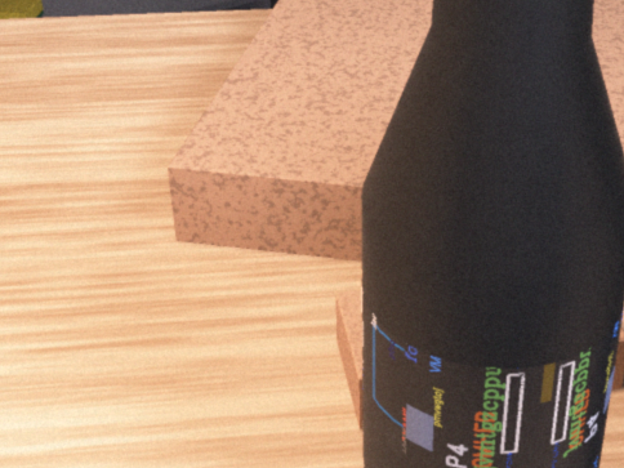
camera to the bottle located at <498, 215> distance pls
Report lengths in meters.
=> 0.205 m
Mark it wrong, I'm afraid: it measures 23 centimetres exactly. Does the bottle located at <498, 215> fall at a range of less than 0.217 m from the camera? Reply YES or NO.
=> NO
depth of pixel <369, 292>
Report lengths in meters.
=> 0.266 m
